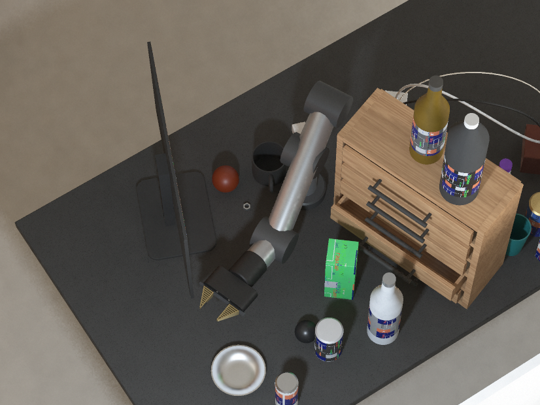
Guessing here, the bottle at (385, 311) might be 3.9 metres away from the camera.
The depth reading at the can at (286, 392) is 4.17 metres.
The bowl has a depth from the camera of 4.33 metres.
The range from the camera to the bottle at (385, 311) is 4.2 metres.
